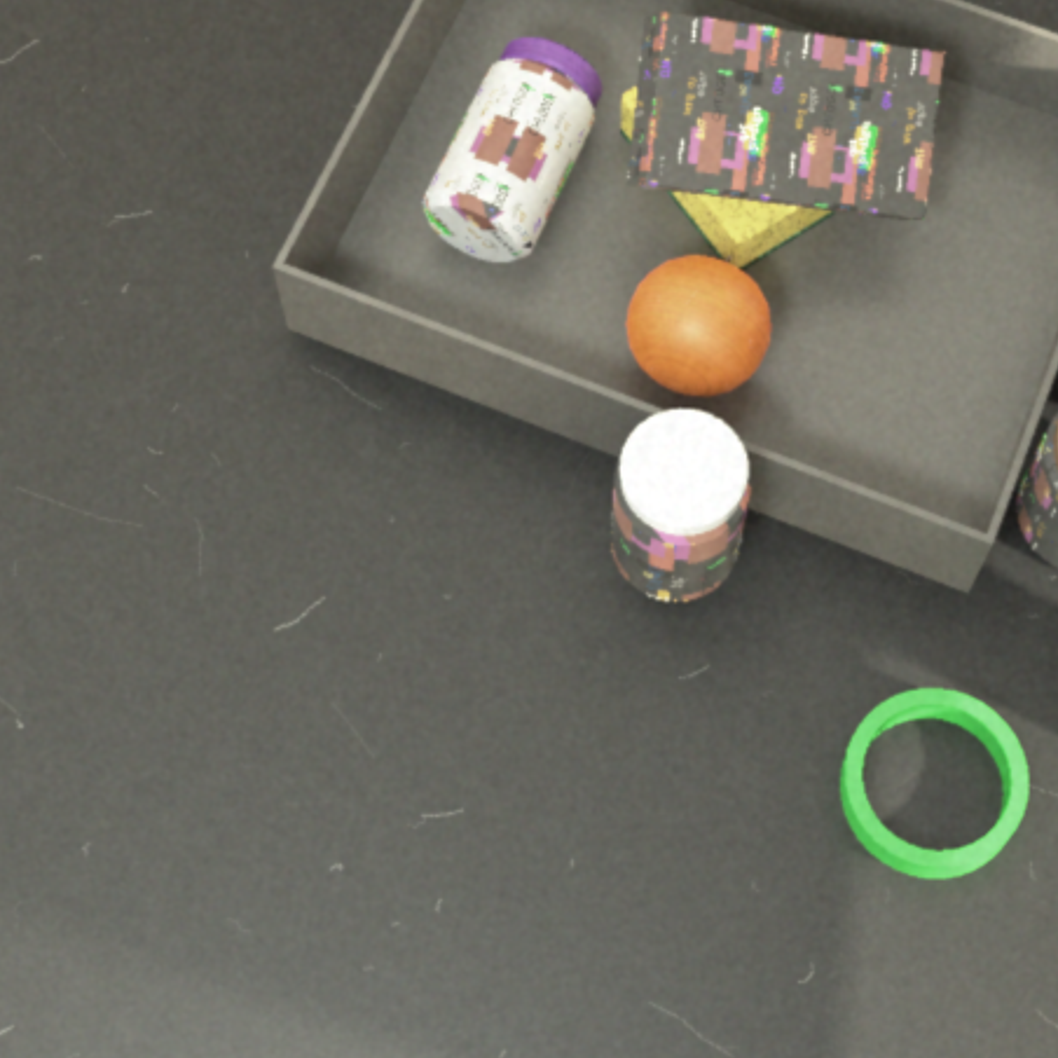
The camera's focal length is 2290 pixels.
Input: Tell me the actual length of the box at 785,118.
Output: It comes to about 0.17 m.
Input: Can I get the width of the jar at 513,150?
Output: 0.06 m wide.
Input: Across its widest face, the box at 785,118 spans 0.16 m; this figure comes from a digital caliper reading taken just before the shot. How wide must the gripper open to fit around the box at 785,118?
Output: 0.16 m
